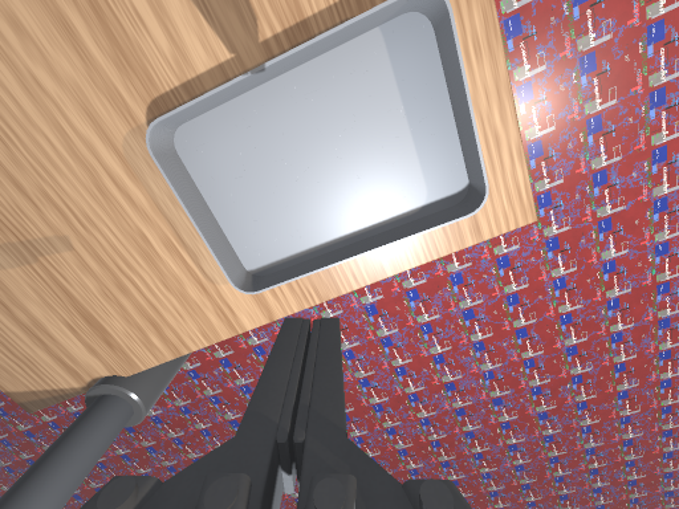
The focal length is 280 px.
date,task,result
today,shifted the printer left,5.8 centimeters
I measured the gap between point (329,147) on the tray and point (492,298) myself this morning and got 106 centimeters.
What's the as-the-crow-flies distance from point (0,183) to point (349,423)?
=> I get 146.8 centimeters.
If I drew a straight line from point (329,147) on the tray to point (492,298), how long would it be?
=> It comes to 106 centimeters.
